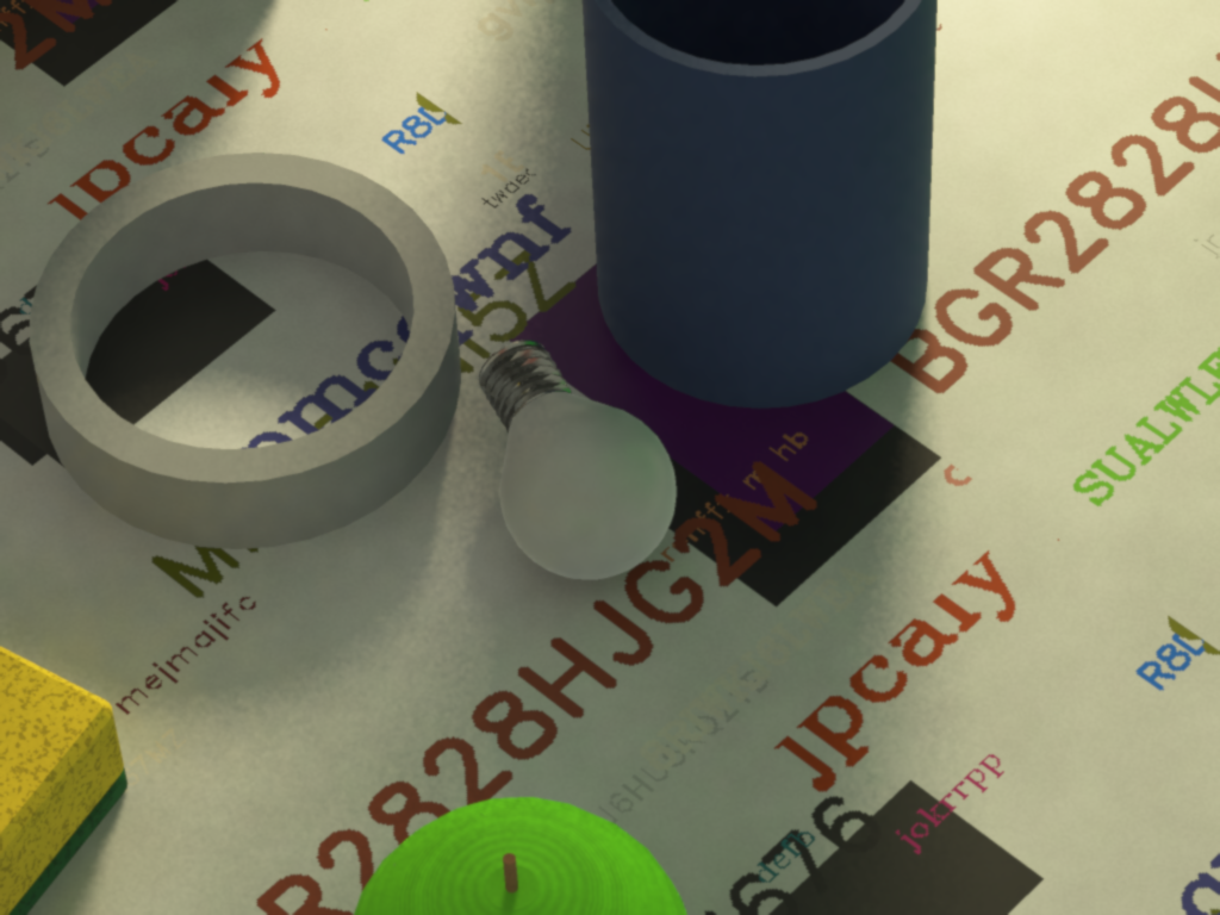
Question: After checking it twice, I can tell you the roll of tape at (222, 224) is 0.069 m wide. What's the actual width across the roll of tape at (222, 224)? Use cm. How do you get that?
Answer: Real size = 6.9 cm (from the question)
Answer: 6.9 cm
